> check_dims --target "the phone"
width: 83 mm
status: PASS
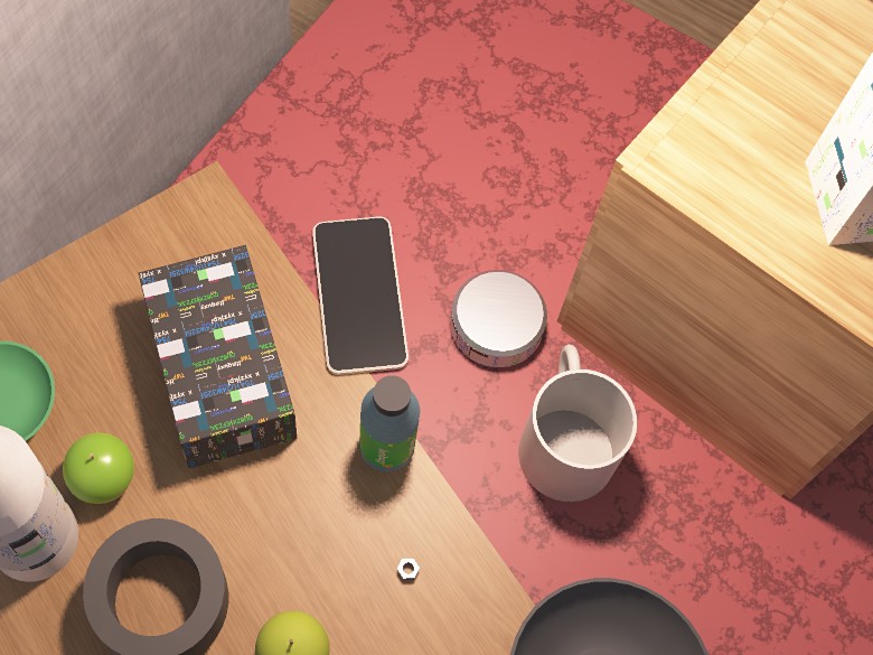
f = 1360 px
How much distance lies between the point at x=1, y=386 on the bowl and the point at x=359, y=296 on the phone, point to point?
383 mm
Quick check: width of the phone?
83 mm
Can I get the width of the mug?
101 mm
